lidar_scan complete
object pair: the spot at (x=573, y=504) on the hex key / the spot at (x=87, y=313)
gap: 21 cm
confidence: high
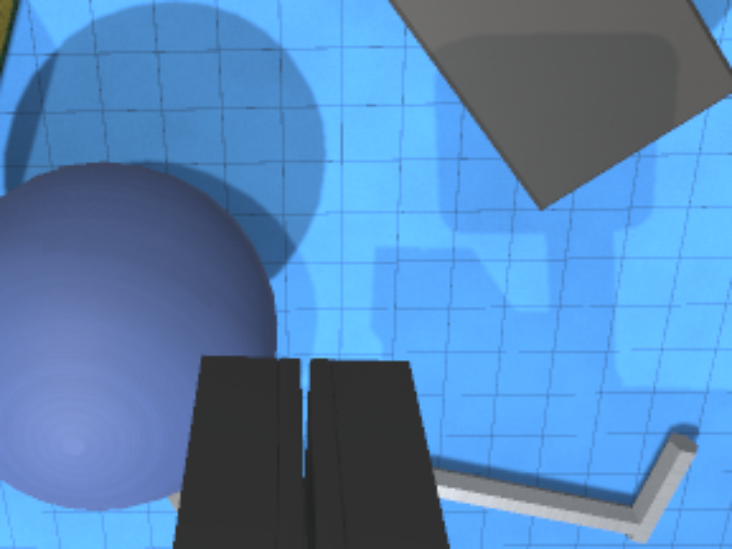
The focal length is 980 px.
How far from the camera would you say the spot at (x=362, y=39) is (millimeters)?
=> 278 millimetres
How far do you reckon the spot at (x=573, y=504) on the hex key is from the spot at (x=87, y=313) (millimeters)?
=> 210 millimetres
